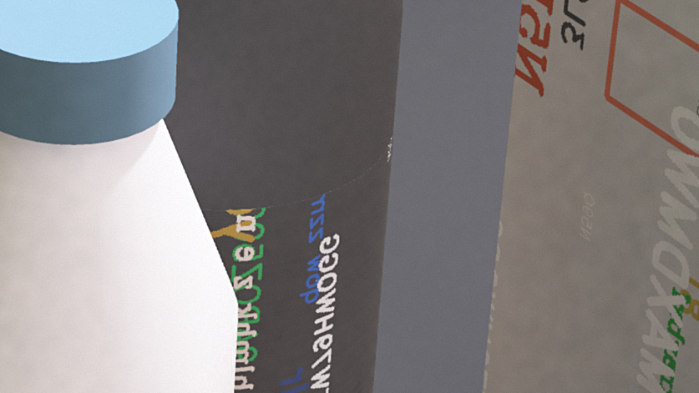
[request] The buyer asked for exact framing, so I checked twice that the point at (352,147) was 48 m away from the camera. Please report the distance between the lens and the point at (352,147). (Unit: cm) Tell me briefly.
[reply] I think there's been a mix-up: it looks like 48.2 cm, not 48 m.
